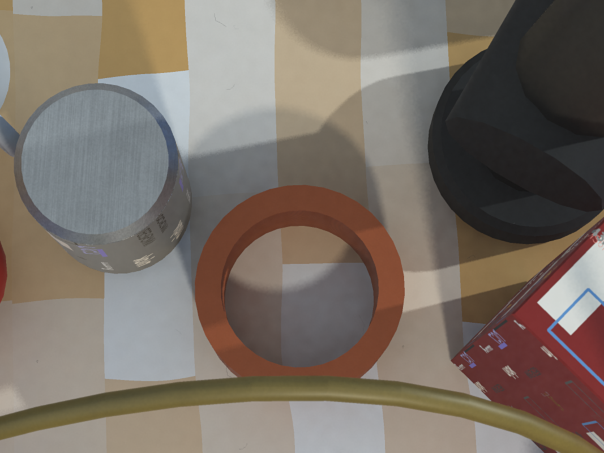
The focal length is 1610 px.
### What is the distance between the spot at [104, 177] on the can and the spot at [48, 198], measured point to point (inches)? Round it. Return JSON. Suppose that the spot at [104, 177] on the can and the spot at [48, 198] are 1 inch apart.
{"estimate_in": 1}

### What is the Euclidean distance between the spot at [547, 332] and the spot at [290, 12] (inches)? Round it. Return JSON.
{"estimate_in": 12}

